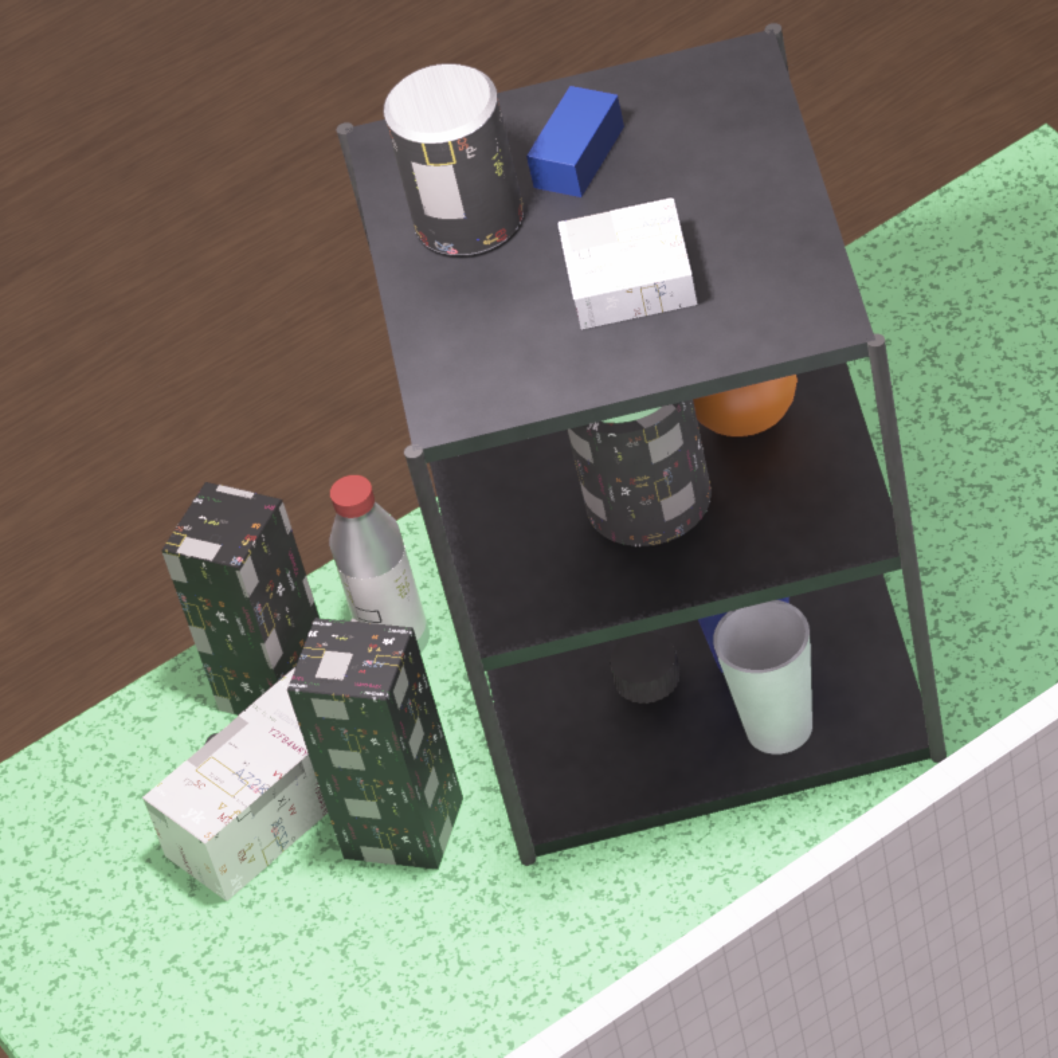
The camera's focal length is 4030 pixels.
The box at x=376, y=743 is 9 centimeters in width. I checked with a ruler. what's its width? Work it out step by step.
Actual span = 9.0 cm (from the question)
There's nothing to calculate: the width is 9.0 cm.
